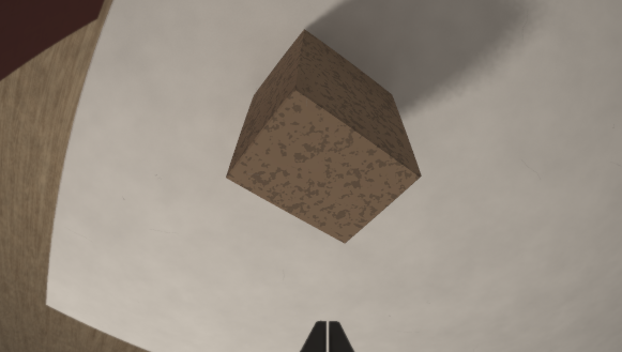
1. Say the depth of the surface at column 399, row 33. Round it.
0.23 m
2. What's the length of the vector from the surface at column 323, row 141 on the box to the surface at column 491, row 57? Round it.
0.15 m
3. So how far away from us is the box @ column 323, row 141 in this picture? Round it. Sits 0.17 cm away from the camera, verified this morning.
Roughly 0.17 m. The 0.17 cm figure must have the wrong number or unit.
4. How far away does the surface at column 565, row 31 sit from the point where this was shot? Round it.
0.22 m
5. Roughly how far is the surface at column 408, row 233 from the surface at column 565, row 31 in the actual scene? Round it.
0.21 m
